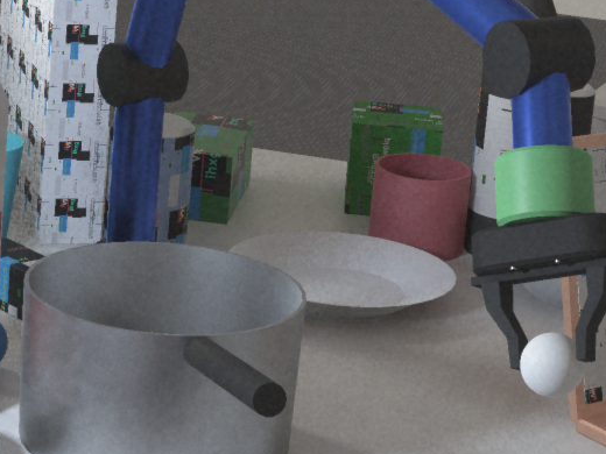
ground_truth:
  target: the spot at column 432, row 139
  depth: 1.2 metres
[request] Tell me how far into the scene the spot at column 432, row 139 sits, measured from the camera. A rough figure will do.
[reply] 1.2 metres
